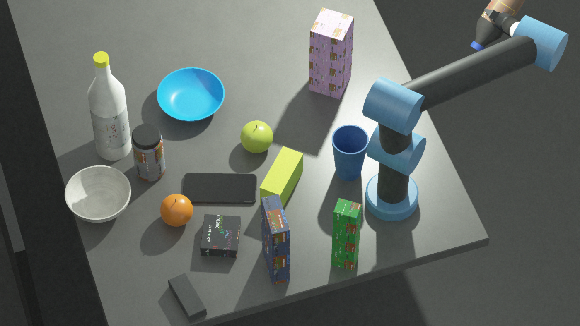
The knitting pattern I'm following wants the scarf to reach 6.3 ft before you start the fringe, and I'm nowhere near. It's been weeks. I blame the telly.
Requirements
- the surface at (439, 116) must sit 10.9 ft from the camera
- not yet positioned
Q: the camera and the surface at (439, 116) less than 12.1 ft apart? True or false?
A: False.
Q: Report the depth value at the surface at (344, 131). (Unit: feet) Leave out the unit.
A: 11
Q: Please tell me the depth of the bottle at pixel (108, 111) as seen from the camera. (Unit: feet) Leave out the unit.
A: 10.8
